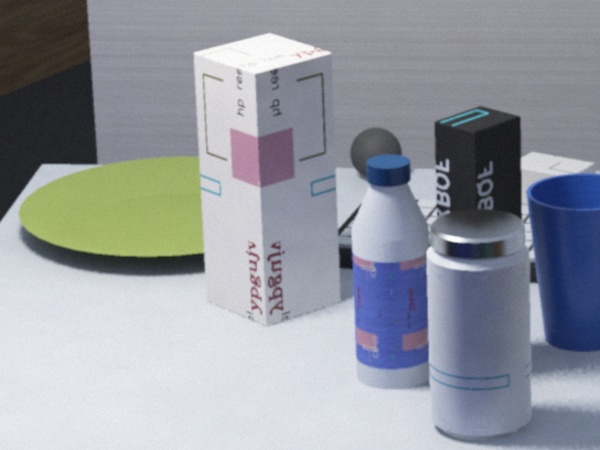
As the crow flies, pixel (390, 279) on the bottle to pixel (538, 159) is 0.42 metres.
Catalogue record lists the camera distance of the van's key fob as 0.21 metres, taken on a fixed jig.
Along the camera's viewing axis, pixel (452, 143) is 2.01 metres out.
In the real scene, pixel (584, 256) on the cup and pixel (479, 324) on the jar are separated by 0.17 metres, point to point.
